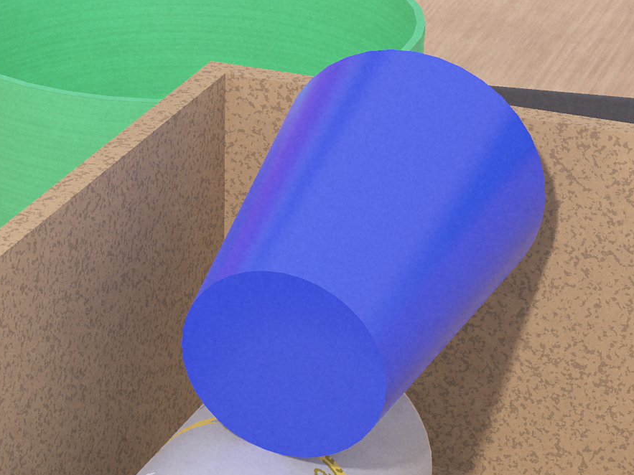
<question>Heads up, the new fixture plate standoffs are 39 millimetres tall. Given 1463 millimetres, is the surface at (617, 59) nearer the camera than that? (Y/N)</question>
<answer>Y</answer>
